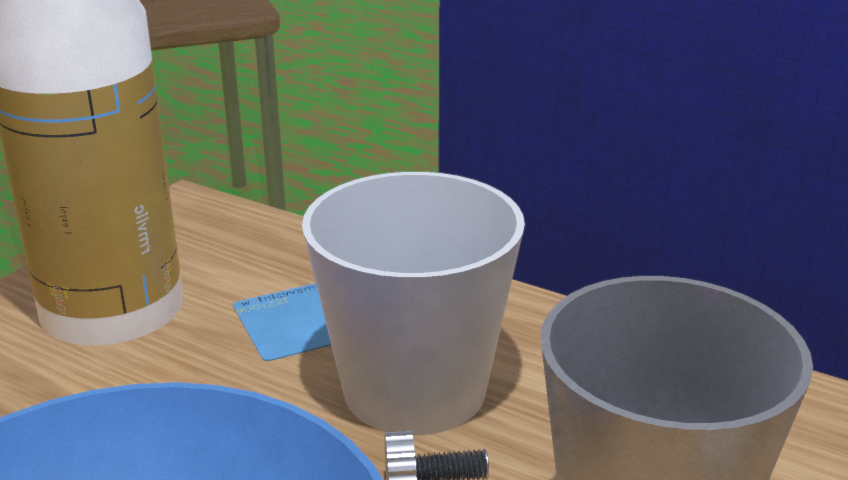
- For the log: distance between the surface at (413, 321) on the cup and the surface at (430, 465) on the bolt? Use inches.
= 2.1
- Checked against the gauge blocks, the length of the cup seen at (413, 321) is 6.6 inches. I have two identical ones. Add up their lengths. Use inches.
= 13.2
